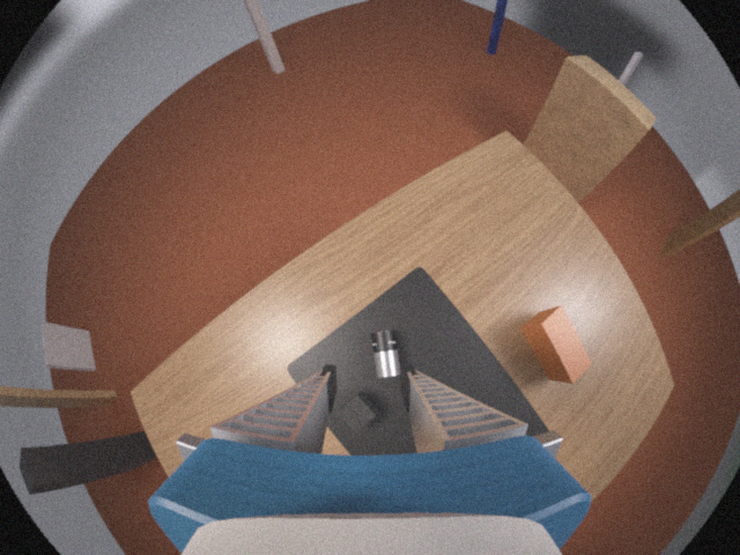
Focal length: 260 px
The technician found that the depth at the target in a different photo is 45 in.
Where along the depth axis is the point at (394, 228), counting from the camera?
The camera sees the point at (394, 228) at a depth of 16 in.
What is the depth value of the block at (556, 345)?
The scene depth at the block at (556, 345) is 10.8 in.
